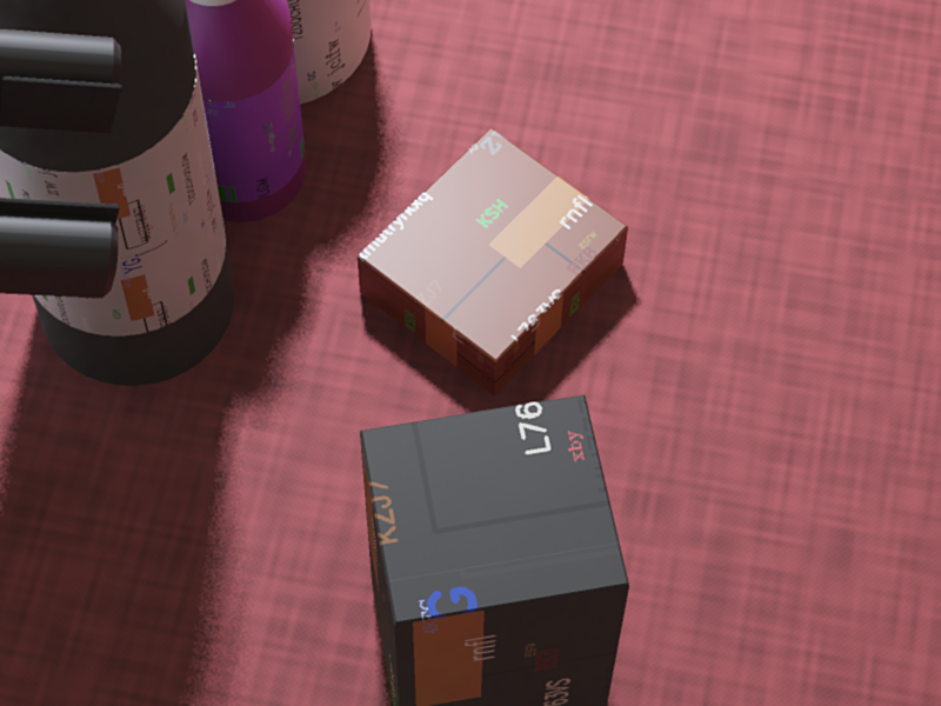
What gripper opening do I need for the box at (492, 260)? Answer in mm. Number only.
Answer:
83
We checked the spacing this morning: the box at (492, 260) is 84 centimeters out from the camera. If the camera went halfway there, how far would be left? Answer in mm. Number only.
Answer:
420
